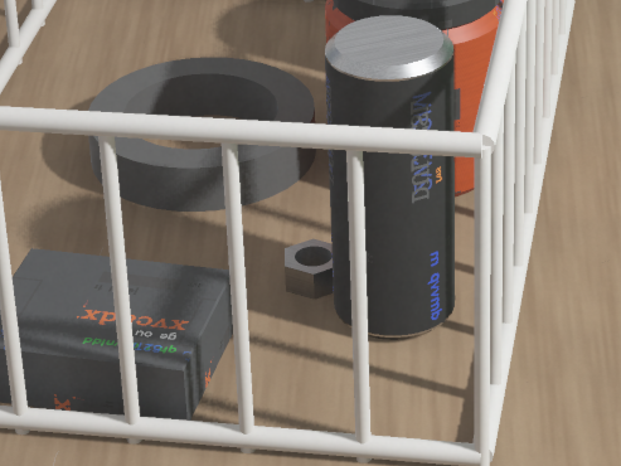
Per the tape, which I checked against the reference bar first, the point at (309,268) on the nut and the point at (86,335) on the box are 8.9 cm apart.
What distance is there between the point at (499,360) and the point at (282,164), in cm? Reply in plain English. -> It comes to 15.2 cm.
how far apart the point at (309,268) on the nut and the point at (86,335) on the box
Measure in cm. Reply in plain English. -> It comes to 8.9 cm.
